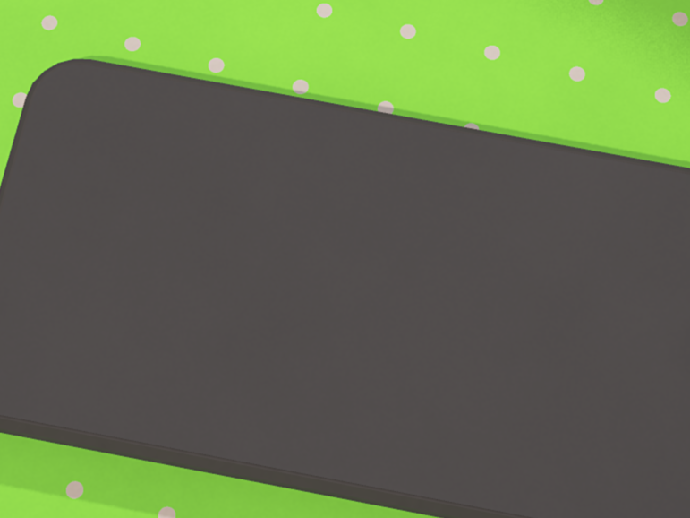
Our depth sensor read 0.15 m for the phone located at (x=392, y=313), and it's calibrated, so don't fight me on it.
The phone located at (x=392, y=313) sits 0.15 m from the camera.
